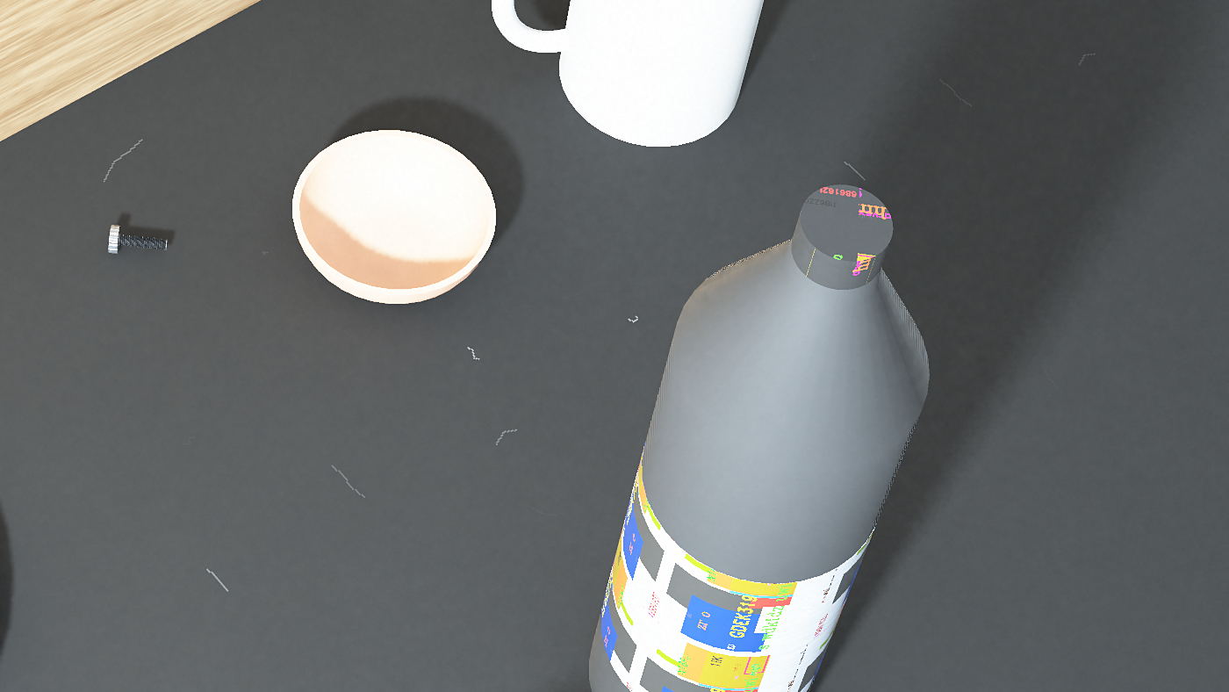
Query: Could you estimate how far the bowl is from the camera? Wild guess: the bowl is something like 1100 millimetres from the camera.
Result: Approximately 1322 millimetres.
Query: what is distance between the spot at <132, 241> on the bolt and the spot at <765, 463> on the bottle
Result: Approximately 393 millimetres.
